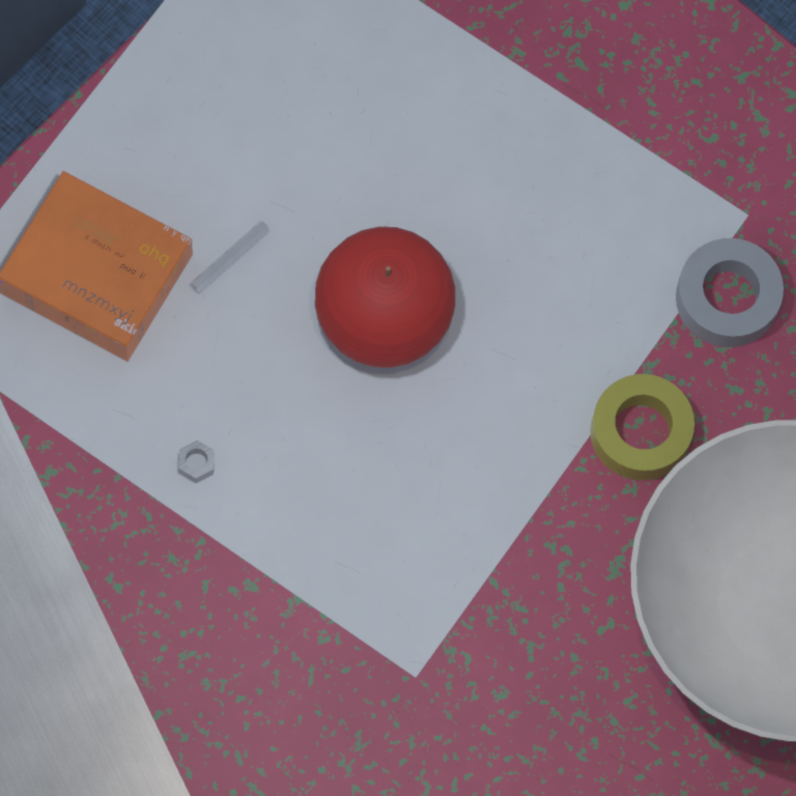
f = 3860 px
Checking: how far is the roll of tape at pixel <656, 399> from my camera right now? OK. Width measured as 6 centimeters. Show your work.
True size = 6.0 cm (your figure)
Opposite edges: (594, 413), (691, 441)
Size in pixels = √((691 - 594)² + (441 - 413)²) = 101 px
Depth = focal length · true size / size in pixels = 3860 · 6.0 / 101 = 229.3 cm
